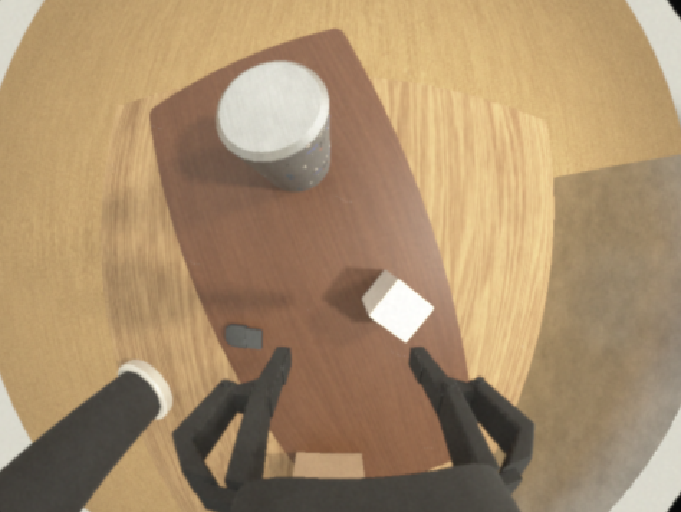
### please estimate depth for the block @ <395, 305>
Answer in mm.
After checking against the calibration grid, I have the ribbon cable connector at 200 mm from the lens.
203 mm

